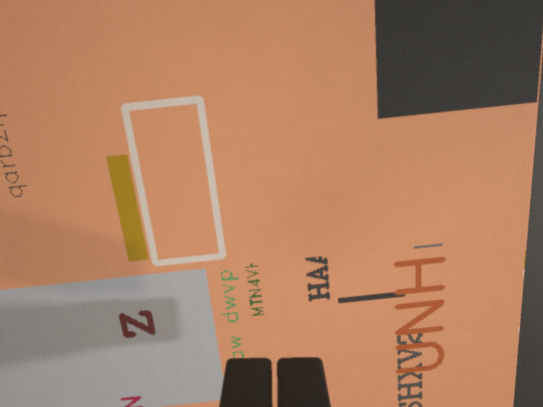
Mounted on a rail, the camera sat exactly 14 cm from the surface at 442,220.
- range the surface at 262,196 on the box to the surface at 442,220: 6 cm
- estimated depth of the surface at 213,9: 12 cm
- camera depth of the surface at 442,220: 14 cm
